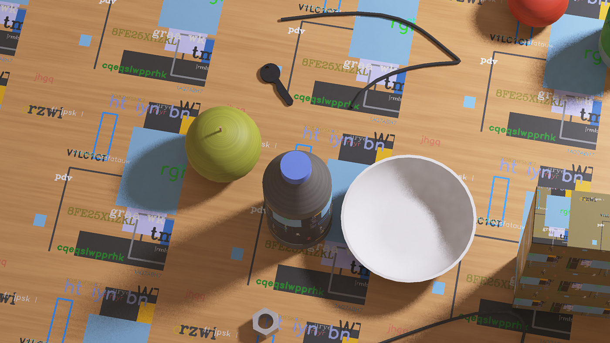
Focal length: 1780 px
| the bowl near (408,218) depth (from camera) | 1.86m |
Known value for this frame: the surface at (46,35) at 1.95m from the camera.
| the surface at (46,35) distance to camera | 1.95m |
